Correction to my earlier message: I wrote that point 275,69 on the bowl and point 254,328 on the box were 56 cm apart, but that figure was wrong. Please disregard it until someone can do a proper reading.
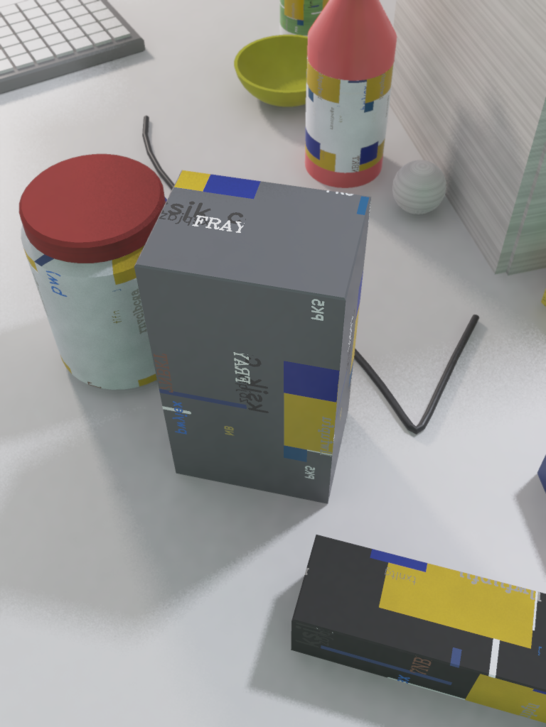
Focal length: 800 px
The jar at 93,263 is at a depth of 41.9 cm.
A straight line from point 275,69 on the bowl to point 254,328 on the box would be 45.5 cm long.
